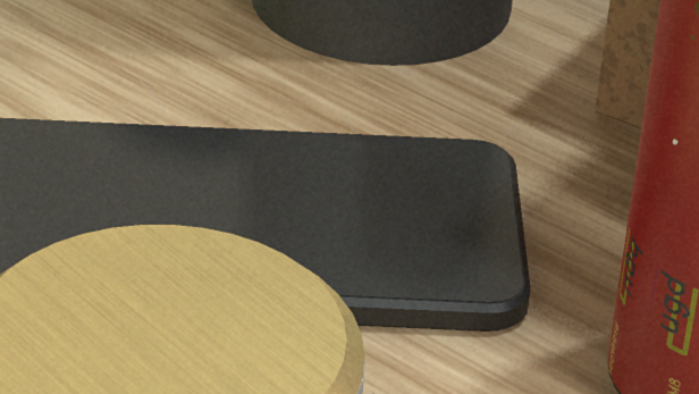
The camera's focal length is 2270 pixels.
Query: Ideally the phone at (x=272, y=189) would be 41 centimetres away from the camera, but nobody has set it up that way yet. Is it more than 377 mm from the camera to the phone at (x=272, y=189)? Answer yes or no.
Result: Yes
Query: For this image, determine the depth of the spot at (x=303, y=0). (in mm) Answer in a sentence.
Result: I'd estimate 625 mm.
